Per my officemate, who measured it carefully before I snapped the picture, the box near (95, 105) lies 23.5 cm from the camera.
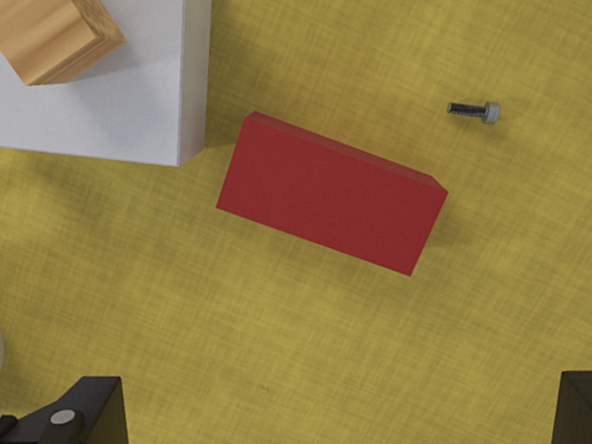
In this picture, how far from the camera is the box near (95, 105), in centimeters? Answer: 23.5 cm.
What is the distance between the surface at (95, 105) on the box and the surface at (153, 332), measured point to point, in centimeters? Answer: 15 cm.
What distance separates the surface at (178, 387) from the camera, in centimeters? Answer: 33.7 cm.
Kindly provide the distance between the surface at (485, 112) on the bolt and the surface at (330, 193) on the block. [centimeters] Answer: 9.3 cm.
